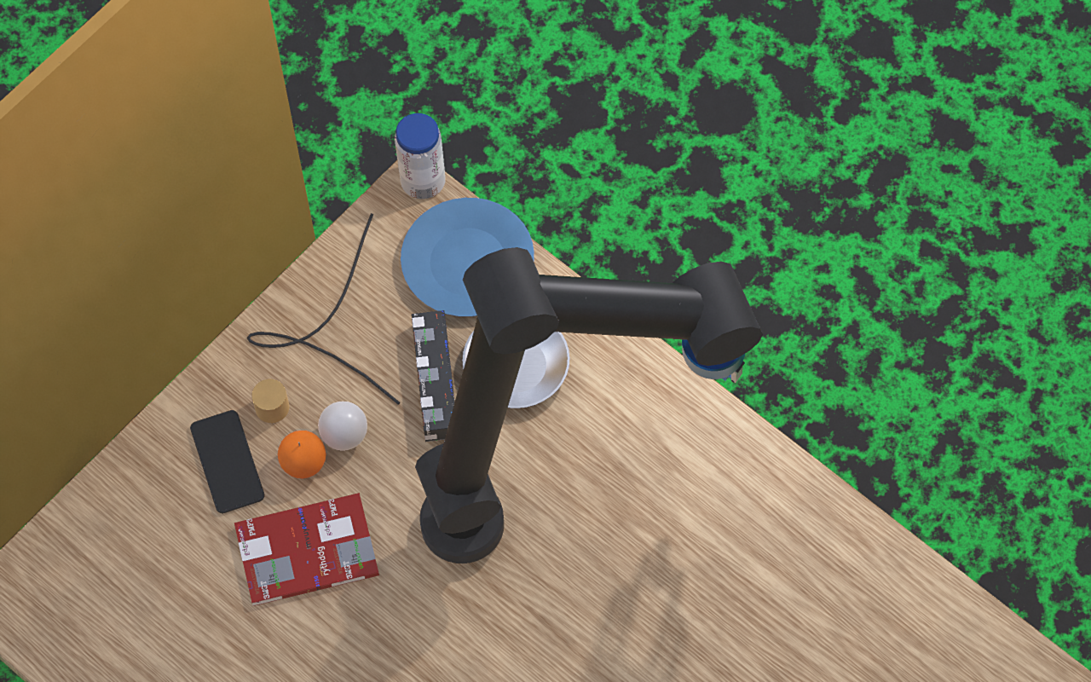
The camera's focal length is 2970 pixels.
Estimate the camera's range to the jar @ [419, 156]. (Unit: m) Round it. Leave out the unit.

4.2

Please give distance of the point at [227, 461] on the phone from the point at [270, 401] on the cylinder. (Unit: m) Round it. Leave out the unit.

0.1

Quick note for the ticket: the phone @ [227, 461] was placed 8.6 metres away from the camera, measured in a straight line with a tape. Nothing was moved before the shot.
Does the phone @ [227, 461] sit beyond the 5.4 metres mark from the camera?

yes

